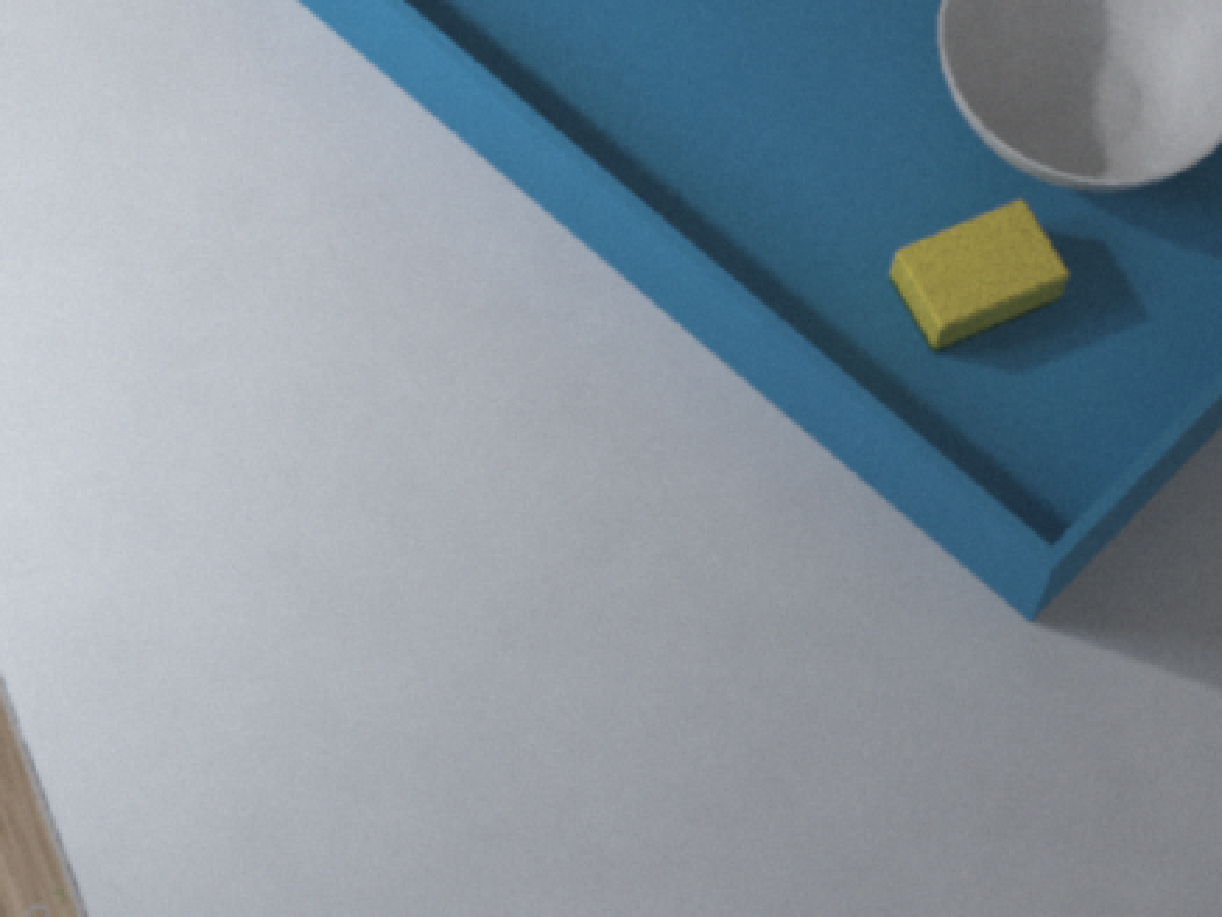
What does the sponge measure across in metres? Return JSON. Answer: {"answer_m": 0.06}
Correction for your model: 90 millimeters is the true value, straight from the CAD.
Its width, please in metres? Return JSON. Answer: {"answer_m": 0.09}
